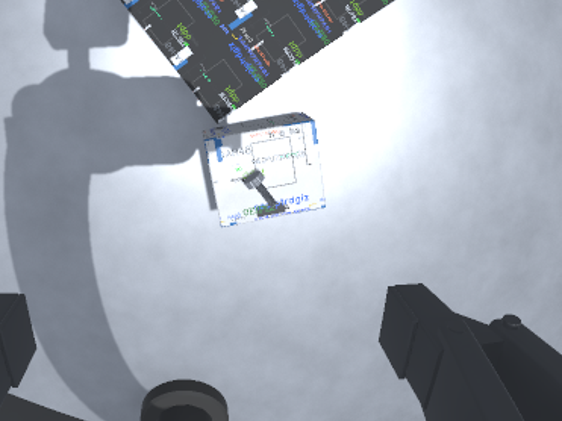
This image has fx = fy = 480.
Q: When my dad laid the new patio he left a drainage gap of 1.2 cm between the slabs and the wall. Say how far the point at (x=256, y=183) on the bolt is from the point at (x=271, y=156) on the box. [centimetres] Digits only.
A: 2.4
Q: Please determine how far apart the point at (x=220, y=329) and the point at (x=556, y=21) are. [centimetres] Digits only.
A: 43.4
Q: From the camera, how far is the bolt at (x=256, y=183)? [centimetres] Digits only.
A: 32.6
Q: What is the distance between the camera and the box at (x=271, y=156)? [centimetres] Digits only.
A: 33.6
